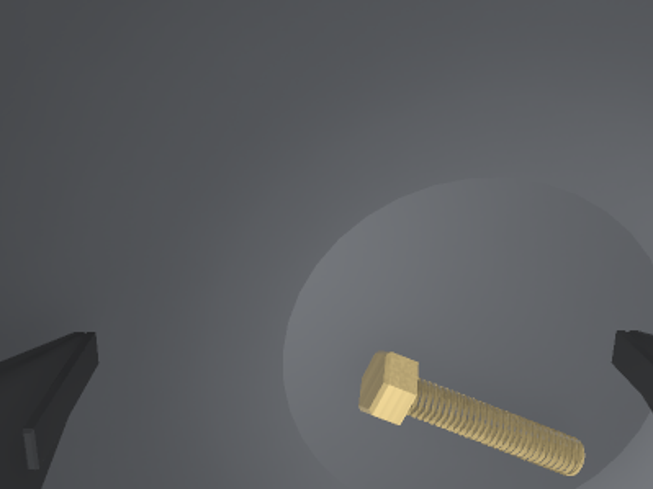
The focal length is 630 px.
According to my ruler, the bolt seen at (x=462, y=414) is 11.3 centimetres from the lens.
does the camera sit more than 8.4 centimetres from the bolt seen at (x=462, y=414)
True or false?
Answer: True
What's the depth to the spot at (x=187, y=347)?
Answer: Roughly 10.9 centimetres
